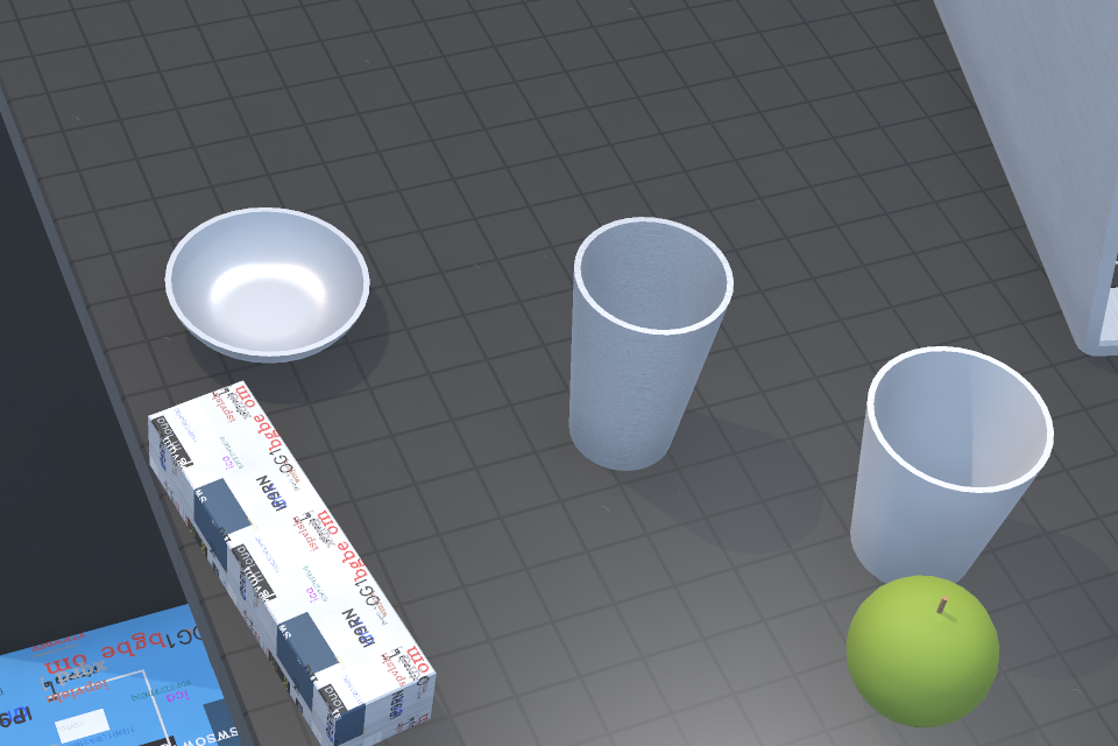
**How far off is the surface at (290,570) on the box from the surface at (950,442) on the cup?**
They're about 321mm apart.

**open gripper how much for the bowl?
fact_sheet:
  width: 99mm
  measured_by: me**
99mm

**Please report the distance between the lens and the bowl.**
That's 1112mm.

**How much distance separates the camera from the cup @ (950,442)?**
The camera is 1047mm from the cup @ (950,442).

